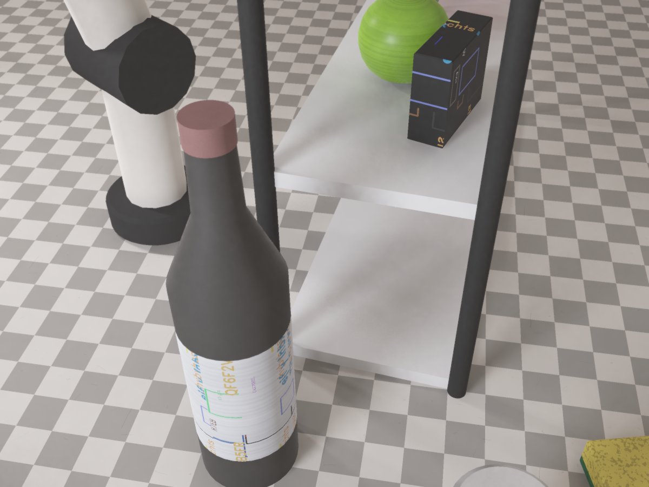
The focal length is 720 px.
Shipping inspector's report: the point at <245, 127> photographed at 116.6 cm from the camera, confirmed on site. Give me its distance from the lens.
116.6 cm

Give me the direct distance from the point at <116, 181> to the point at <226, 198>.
53.8 cm

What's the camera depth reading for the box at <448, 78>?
62.2 cm

